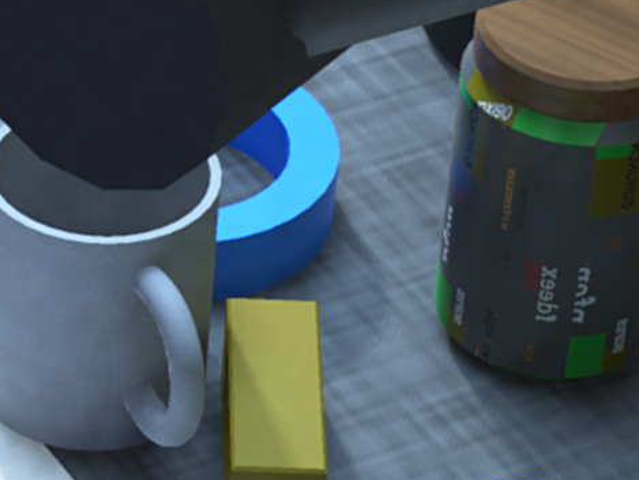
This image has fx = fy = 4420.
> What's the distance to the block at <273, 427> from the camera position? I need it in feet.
4.2
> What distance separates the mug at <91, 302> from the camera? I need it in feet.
4.2
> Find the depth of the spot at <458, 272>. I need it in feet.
4.4
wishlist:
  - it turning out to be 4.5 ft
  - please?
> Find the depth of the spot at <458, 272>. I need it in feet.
4.4
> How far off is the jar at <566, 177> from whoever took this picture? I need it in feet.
4.3
